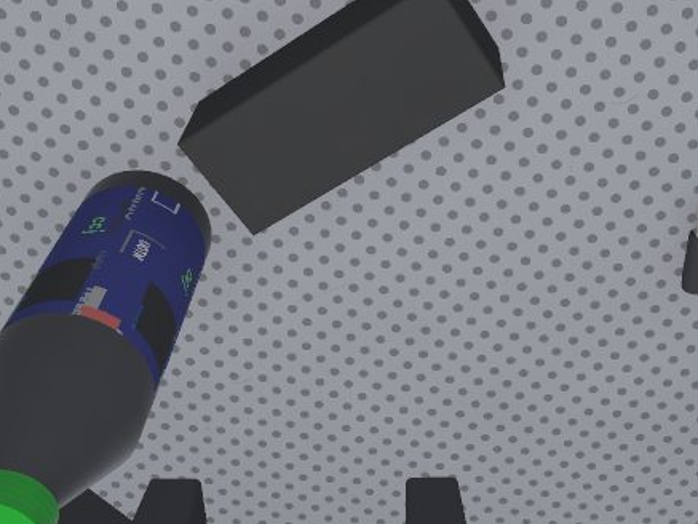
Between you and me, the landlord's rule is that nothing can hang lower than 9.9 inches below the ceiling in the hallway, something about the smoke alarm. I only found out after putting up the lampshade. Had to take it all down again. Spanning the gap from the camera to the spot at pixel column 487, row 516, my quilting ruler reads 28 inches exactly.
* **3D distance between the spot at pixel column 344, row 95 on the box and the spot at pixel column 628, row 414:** 12 inches.
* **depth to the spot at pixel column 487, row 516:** 28 inches.
